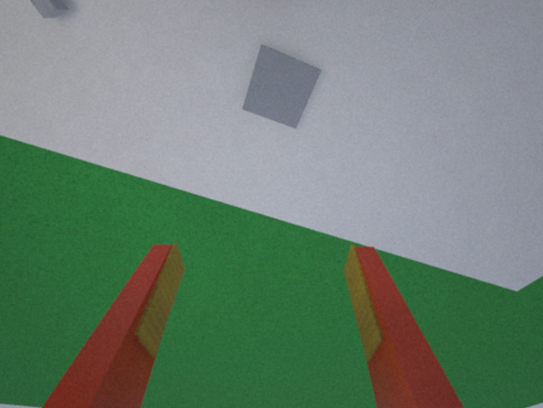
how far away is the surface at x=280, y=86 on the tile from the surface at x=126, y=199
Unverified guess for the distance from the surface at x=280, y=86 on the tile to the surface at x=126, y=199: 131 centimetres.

approx. 114.1 centimetres

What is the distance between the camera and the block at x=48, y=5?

approx. 24.3 centimetres

